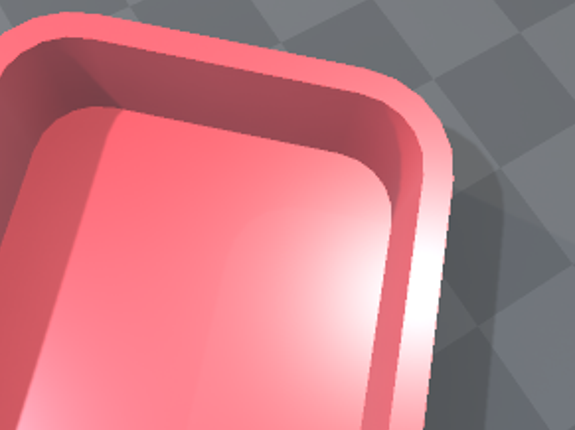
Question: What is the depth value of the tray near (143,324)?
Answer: 6in.

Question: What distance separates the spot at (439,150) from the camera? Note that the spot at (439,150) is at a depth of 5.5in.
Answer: 5.5in.

